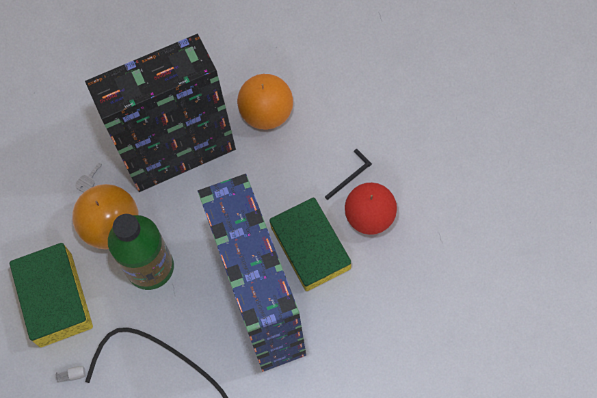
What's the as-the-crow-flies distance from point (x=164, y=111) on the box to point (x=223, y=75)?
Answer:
roughly 0.23 metres
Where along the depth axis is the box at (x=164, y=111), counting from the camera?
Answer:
roughly 1.088 metres
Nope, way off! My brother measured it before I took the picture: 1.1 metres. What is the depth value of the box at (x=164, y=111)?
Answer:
1.1 metres
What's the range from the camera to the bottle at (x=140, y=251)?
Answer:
roughly 1.089 metres
